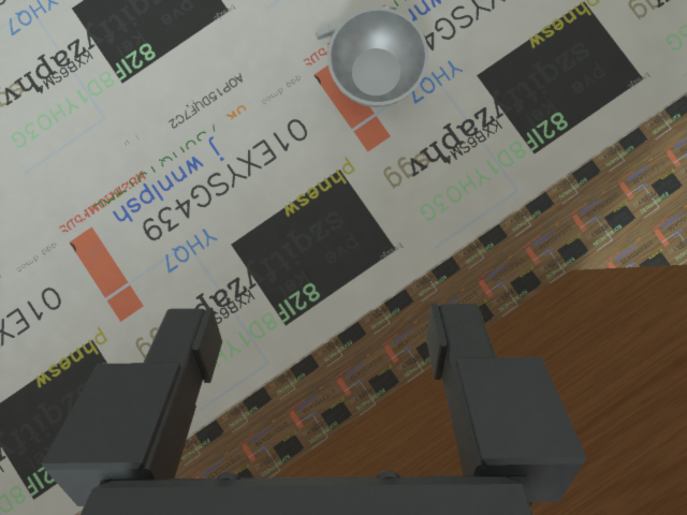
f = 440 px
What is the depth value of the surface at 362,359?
Roughly 117.8 cm.
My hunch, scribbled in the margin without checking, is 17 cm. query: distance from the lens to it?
Roughly 117.8 cm.
